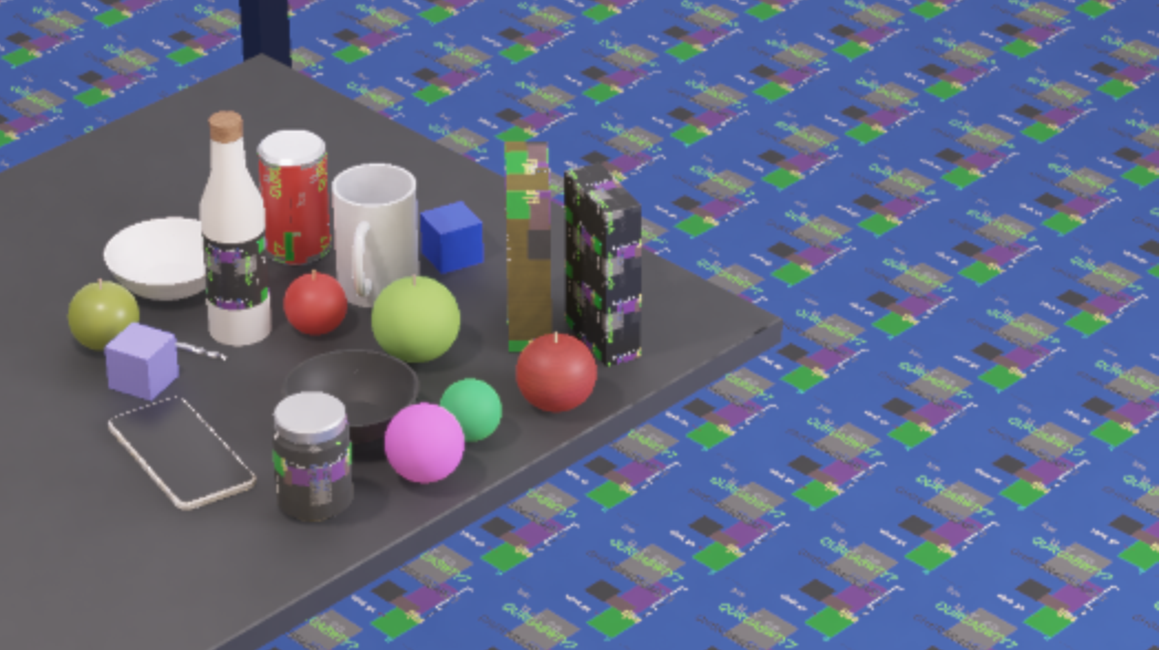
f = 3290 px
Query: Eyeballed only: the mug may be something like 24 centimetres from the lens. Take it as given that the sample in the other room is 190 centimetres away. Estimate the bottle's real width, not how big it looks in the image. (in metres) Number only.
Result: 0.06
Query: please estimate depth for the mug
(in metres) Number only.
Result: 3.15
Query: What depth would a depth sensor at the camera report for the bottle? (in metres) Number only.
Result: 3.08
